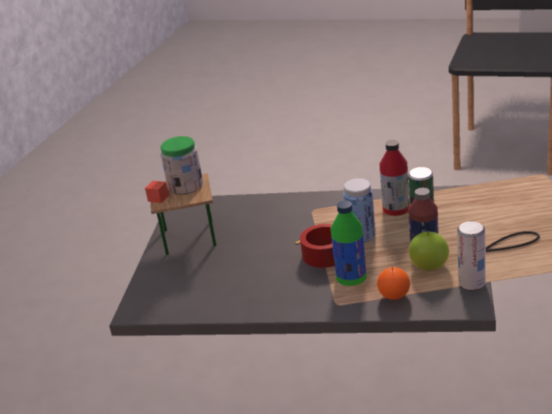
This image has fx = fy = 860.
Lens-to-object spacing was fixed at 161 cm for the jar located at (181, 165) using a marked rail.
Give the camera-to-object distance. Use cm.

The answer is 161 cm.

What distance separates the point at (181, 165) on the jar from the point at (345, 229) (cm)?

I get 35 cm.

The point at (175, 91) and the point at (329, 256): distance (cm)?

Straight line: 266 cm.

